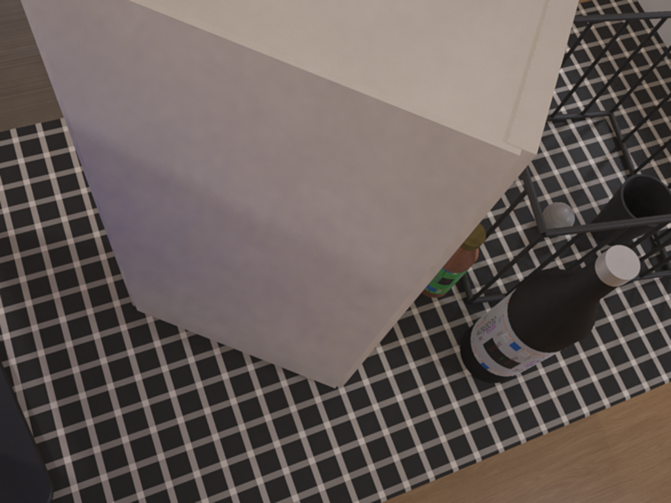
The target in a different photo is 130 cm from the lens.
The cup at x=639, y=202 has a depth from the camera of 90 cm.
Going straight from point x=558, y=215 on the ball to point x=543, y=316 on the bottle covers 28 cm.
